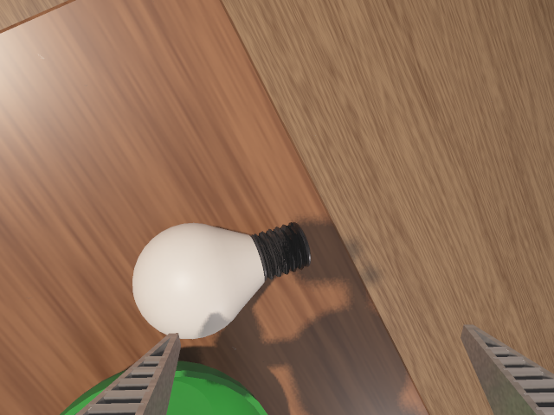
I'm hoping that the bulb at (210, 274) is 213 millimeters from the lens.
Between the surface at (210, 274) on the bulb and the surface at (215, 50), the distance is 118 millimeters.
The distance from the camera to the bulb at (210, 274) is 165 millimeters.
